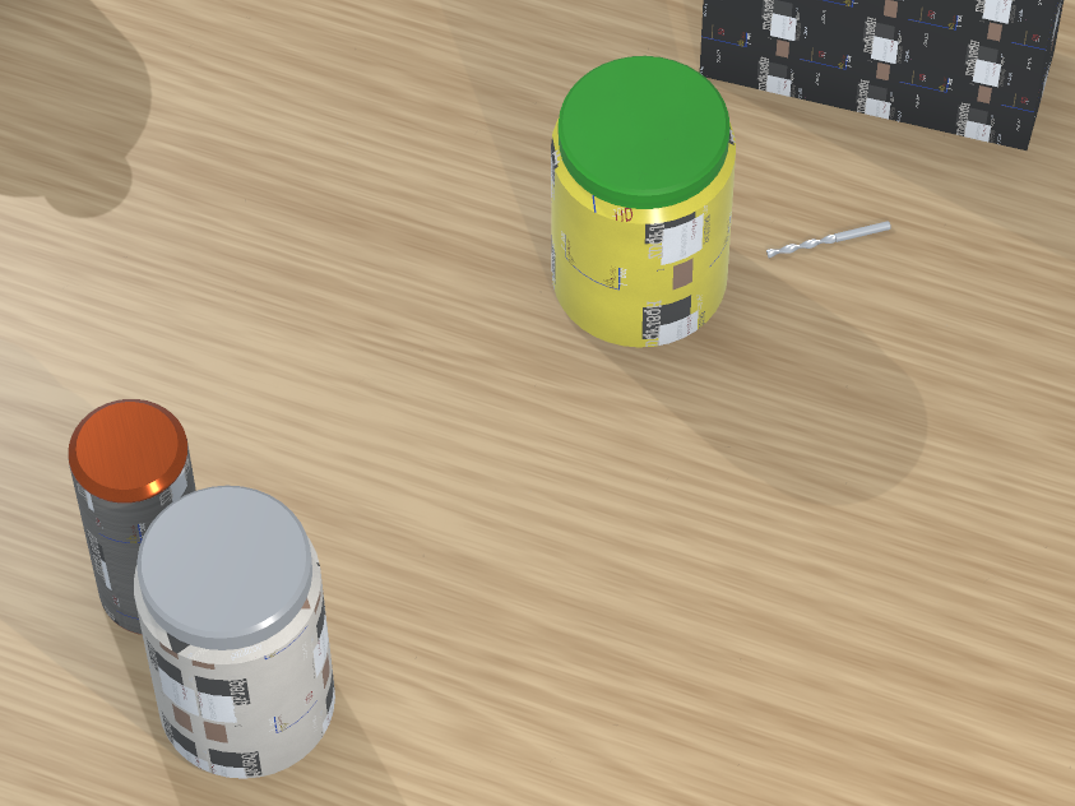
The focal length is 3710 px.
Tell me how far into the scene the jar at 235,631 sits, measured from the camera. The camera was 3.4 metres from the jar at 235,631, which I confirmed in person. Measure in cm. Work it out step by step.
Depth: about 340.0 cm, as given
There's nothing to calculate: the depth is 340.0 cm.
